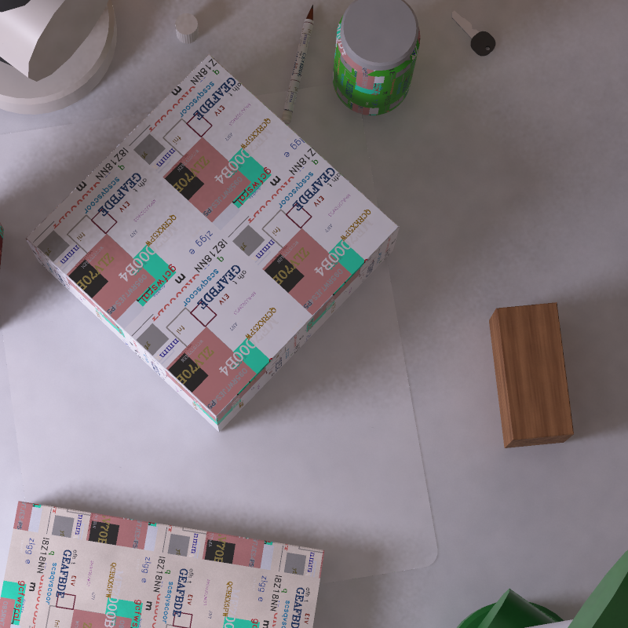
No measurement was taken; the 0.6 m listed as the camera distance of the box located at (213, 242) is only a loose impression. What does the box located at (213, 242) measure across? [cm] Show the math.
Depth ~ 147.8 cm
Endpoints: (117, 146), (312, 333)
Size in the image = sqrt((312 - 117)**2 + (333 - 146)**2) = 270 px
Focal length ~ 1890 px
Actual size = depth * size in the image / focal length = 147.8 * 270 / 1890 = 21.1 cm
